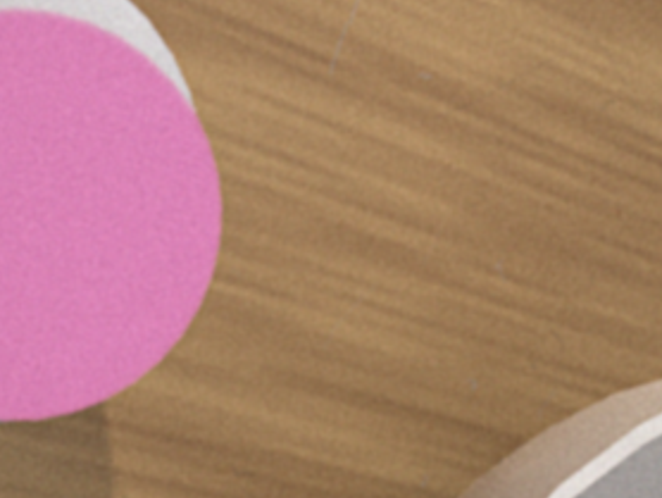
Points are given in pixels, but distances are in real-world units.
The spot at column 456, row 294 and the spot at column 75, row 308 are 5.8 inches apart.
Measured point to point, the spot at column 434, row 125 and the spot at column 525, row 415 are 2.5 inches apart.
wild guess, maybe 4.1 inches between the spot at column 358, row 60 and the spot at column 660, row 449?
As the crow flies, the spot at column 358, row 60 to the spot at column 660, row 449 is 4 inches.
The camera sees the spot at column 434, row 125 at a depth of 8.5 inches.
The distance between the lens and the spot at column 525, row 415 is 9.2 inches.
